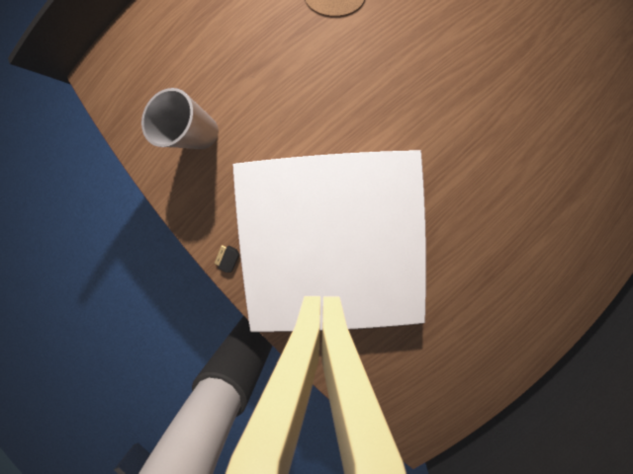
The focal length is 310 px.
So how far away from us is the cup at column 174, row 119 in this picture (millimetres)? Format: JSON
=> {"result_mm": 342}
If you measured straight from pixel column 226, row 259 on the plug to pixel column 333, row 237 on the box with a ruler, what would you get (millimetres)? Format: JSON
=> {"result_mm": 145}
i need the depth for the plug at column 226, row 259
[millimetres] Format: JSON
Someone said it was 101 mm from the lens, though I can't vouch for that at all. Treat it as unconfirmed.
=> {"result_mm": 394}
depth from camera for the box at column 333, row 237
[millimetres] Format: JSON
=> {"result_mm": 350}
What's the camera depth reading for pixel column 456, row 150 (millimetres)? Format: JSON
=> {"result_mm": 366}
